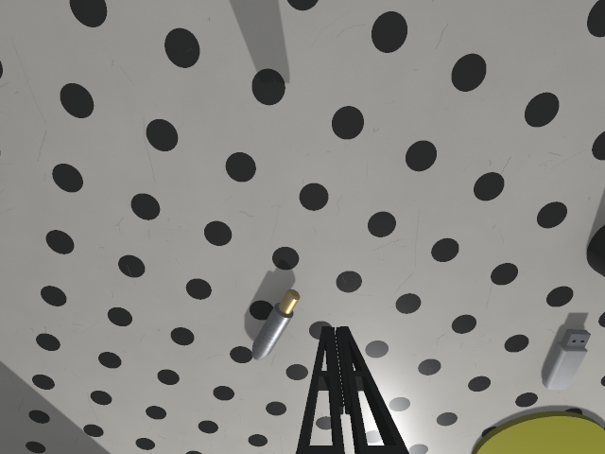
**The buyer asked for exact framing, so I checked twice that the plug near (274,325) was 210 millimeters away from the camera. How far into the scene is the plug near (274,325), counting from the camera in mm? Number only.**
210

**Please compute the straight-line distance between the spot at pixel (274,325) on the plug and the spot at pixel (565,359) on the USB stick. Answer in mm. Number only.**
205

